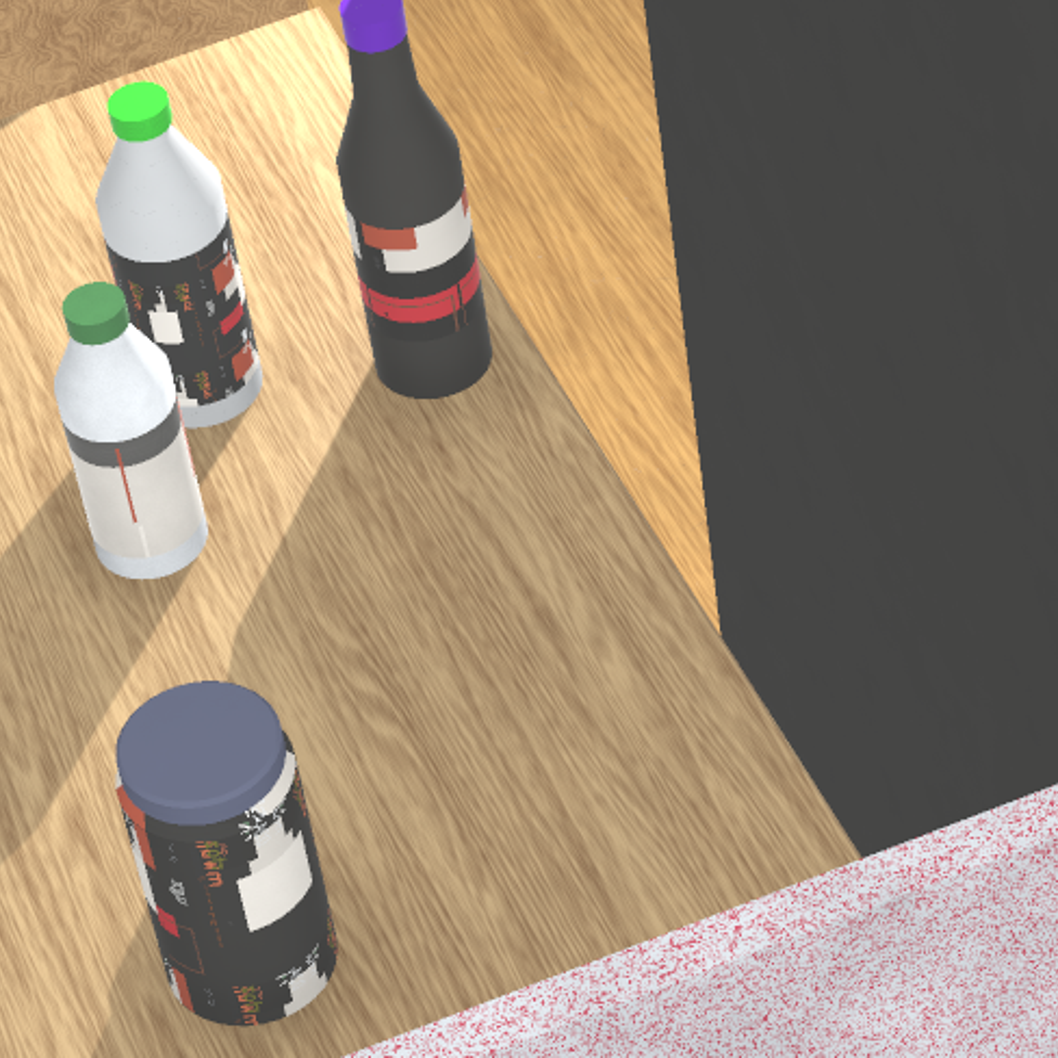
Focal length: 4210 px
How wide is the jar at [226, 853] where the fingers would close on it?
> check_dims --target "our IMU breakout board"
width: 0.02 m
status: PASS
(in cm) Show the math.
Depth ~ 179.3 cm
Endpoints: (139, 875), (310, 832)
Span in the image = sqrt((310 - 139)**2 + (875 - 832)**2) = 176 px
Physical span = depth * span in the image / focal length = 179.3 * 176 / 4210 = 7.5 cm
